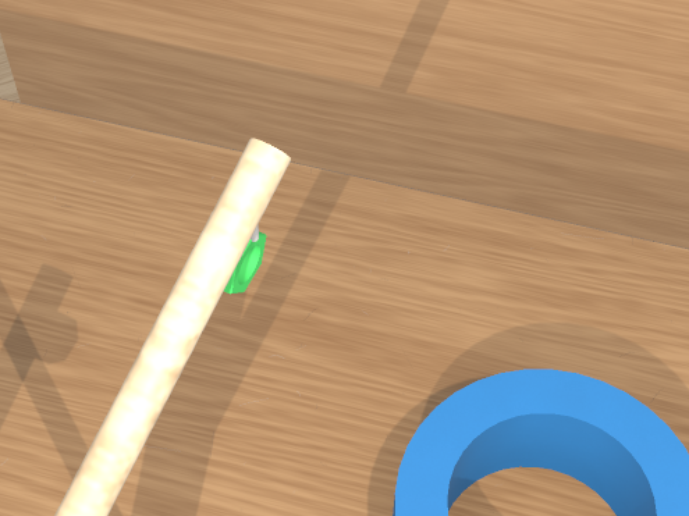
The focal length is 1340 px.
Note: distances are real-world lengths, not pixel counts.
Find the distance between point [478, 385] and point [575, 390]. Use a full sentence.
Measured in 3D, the distance from point [478, 385] to point [575, 390] is 3.7cm.
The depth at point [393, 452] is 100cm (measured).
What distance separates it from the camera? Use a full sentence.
Point [393, 452] sits 100cm from the camera.
